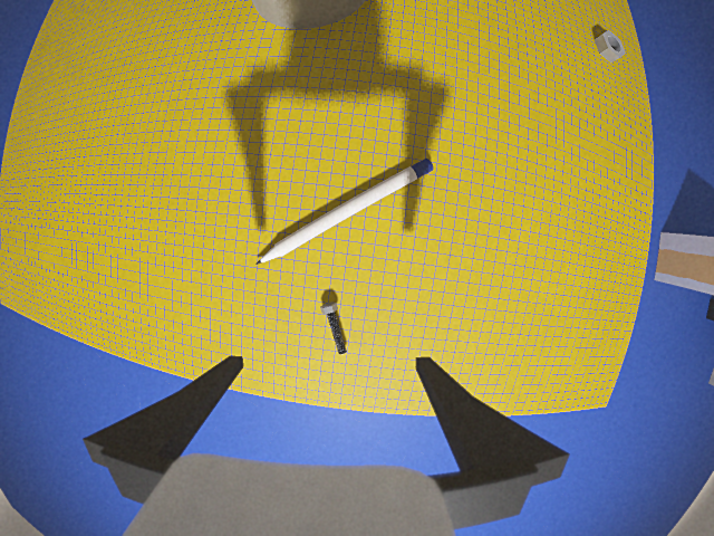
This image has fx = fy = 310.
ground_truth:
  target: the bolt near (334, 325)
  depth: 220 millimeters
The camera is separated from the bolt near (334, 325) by 220 millimeters.
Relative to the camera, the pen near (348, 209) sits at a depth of 207 millimeters.
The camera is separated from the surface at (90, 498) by 1302 millimeters.
